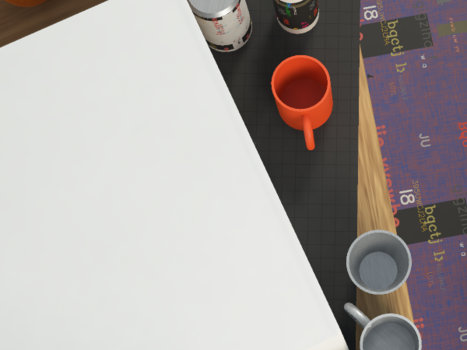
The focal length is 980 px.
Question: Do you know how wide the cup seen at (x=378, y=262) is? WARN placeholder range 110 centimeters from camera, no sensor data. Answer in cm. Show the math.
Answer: Distance from the camera: about 114.2 cm
Opposite edges: (346, 262), (411, 262)
Apparent size = 411 - 346 = 65 px
True size = distance from the camera * apparent size / focal length = 114.2 * 65 / 980 = 7.6 cm
